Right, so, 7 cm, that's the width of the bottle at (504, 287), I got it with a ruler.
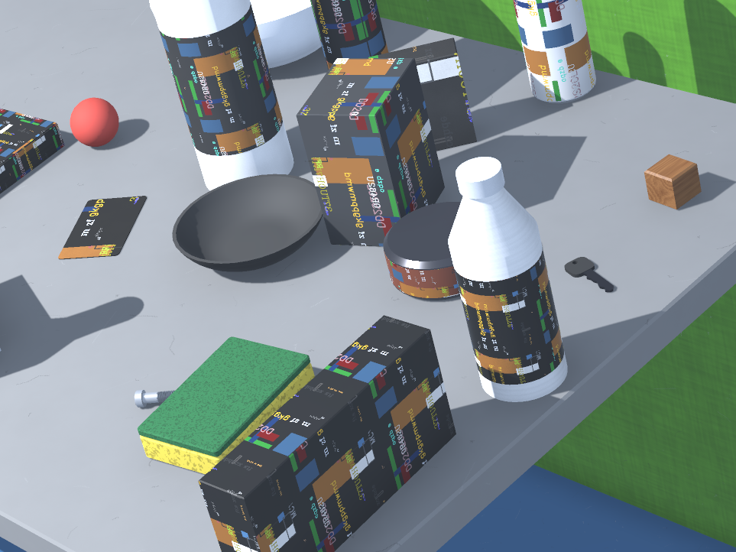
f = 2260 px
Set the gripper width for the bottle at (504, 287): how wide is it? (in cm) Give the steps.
Actual size ~ 7.0 cm (from the question)
There's nothing to calculate: the width is 7.0 cm.
